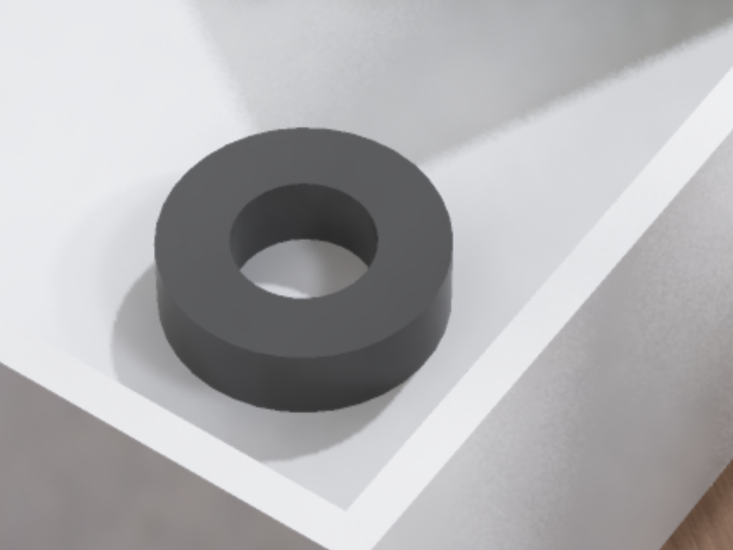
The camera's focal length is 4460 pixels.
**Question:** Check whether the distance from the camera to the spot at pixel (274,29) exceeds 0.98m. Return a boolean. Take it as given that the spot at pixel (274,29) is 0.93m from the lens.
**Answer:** False

